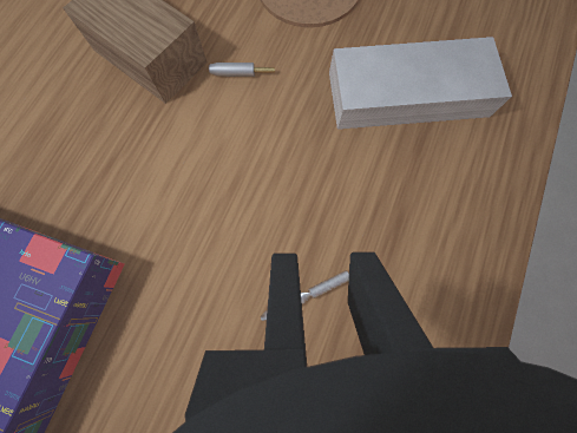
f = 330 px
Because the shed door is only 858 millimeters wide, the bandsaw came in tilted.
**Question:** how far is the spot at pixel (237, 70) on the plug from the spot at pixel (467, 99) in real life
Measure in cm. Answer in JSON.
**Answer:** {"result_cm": 18}

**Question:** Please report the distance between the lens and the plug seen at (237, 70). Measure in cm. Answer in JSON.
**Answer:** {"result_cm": 27.2}

